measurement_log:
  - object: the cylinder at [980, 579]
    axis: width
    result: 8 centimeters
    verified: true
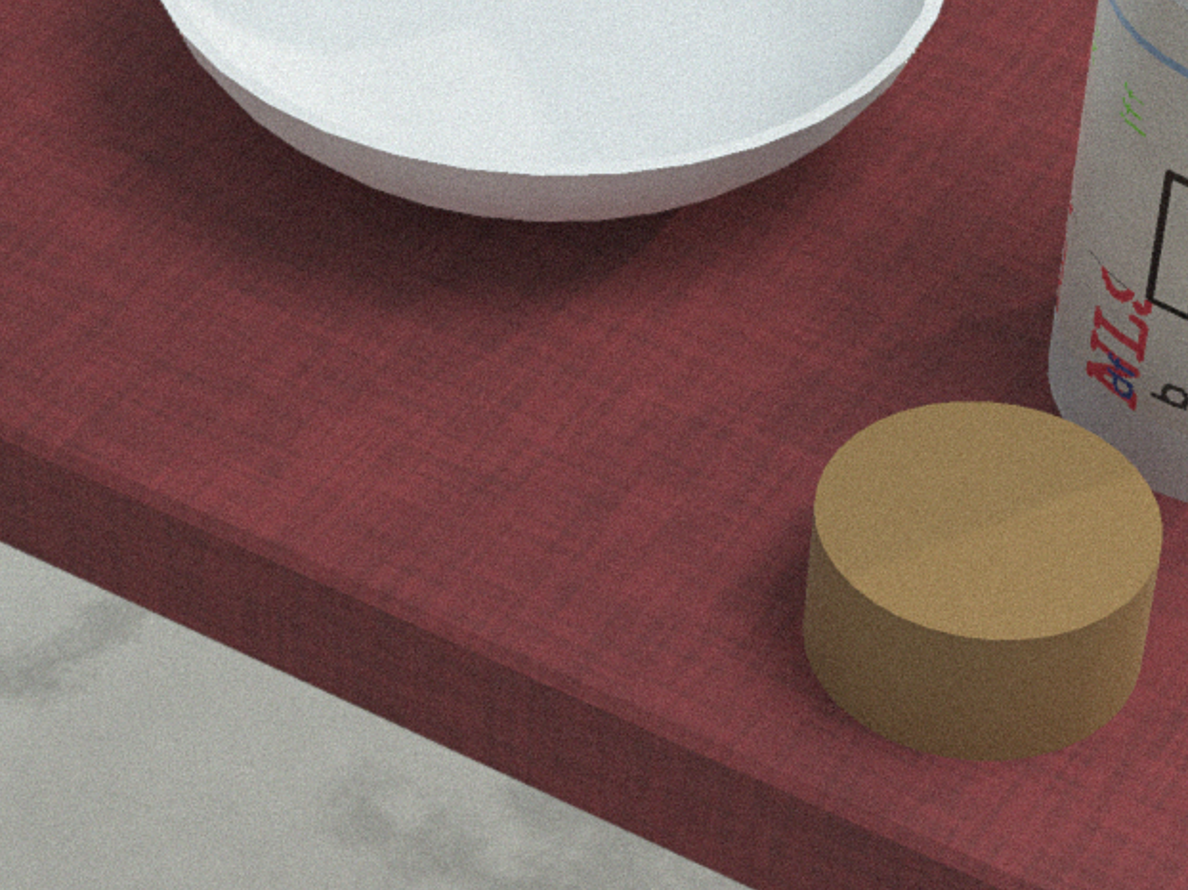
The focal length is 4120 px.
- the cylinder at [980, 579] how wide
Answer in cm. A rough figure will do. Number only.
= 8
